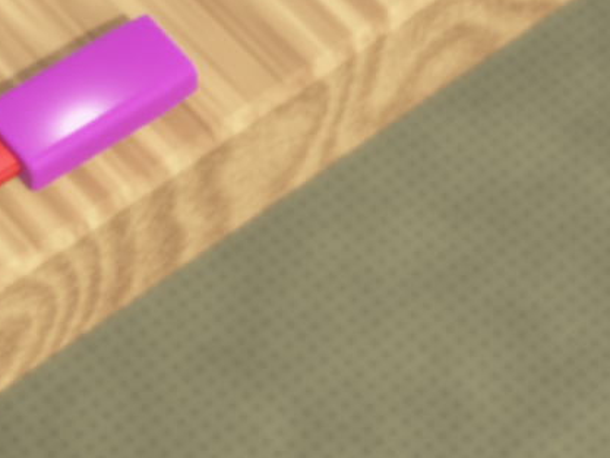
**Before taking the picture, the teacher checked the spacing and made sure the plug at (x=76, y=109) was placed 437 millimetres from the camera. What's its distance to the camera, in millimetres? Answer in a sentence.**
You said it's 437 millimetres.

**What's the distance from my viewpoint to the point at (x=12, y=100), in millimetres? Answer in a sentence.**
That's 437 millimetres.

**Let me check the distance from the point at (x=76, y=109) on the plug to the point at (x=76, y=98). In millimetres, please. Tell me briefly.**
Straight line: 2 millimetres.

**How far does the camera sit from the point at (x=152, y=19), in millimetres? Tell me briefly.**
Depth: 449 millimetres.

